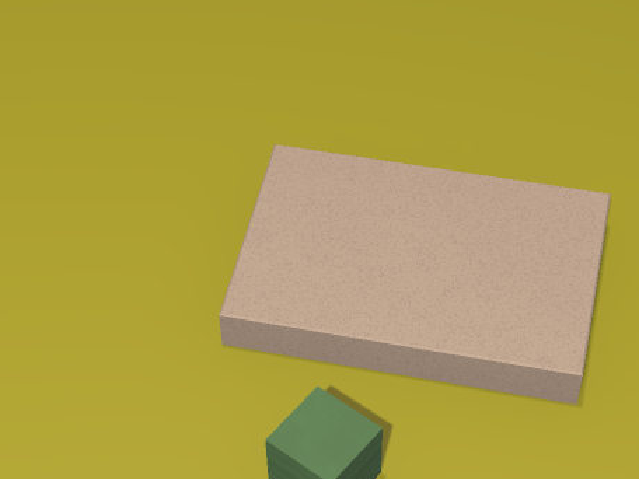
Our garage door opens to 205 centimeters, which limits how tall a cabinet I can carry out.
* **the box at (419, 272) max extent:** 15 centimeters
